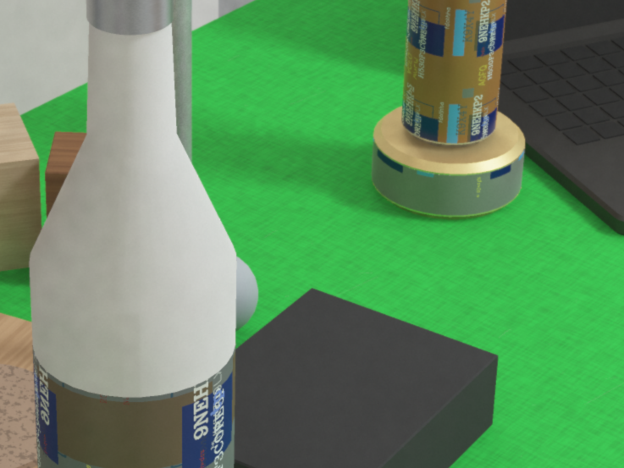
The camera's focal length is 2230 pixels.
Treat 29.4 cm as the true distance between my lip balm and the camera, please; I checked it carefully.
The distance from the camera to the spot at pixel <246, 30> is 142.9 cm.
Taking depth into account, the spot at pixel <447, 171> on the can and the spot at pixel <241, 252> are 12.1 cm apart.
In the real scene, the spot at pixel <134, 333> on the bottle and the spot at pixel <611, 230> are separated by 48.6 cm, point to point.
